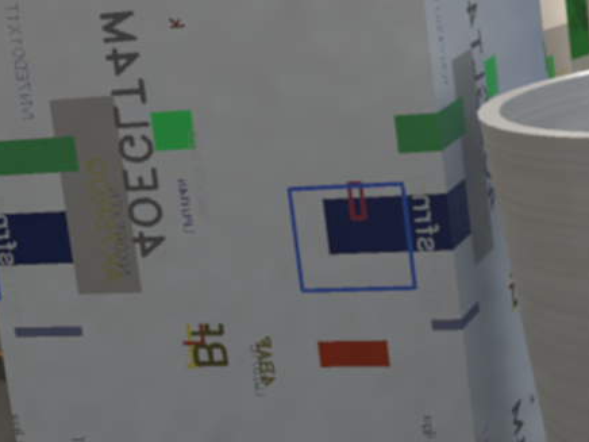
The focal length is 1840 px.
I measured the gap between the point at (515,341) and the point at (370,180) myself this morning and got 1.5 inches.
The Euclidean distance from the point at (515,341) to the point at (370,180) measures 1.5 inches.
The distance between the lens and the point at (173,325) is 9.7 inches.
